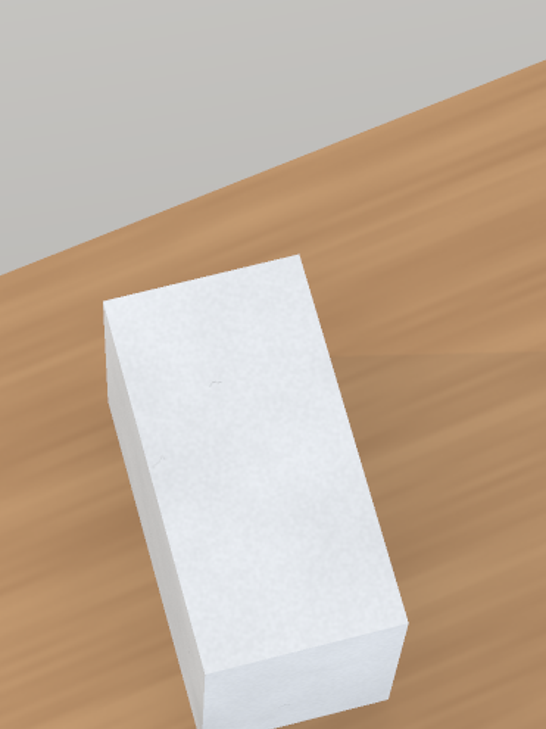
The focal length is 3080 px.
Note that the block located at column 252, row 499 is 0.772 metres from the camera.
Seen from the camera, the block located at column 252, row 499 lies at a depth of 0.772 metres.
